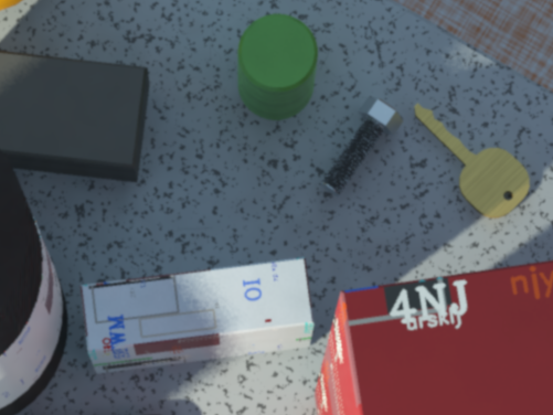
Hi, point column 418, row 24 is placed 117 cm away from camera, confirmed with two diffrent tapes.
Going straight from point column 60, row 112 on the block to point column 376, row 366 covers 31 cm.
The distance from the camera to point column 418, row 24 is 117 cm.
